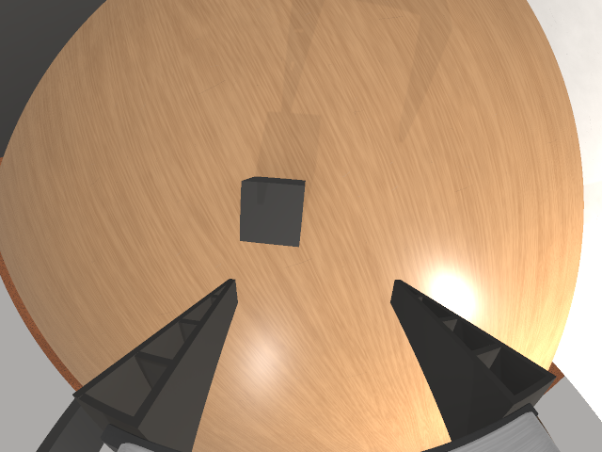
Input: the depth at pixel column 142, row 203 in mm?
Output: 196 mm
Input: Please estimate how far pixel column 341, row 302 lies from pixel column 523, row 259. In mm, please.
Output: 237 mm
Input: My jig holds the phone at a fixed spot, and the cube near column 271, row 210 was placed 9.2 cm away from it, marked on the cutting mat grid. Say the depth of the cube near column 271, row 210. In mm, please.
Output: 92 mm
